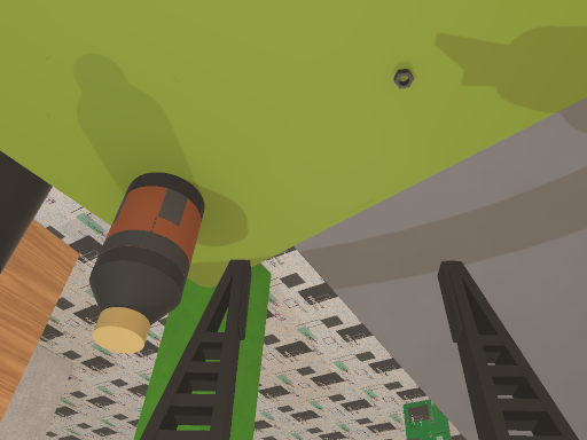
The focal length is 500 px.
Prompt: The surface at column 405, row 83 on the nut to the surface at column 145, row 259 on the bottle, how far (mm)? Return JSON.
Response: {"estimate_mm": 187}

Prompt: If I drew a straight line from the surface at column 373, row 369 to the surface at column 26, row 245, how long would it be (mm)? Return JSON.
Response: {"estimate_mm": 1583}

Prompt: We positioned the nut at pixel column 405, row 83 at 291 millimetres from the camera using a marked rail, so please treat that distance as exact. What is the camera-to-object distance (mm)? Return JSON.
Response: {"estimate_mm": 291}

